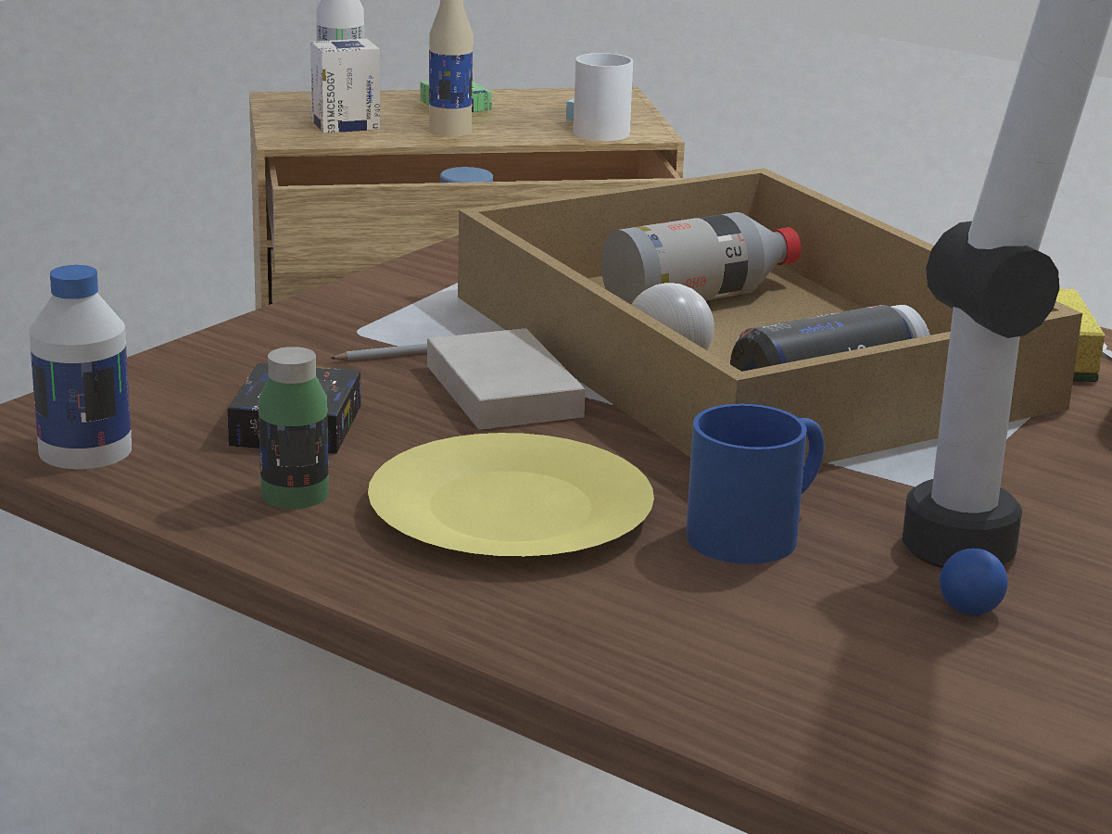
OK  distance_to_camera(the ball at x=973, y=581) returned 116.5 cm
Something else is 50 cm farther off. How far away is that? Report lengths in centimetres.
166.5
